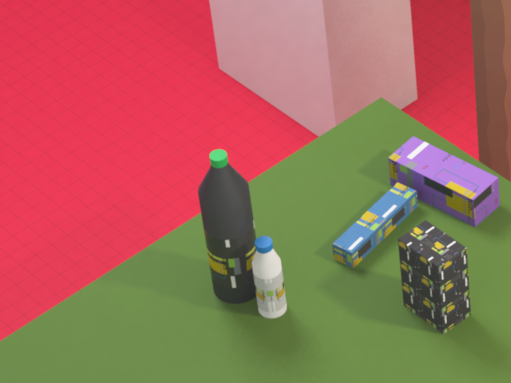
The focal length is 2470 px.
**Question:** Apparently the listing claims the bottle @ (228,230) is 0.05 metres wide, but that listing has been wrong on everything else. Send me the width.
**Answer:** 0.09 metres

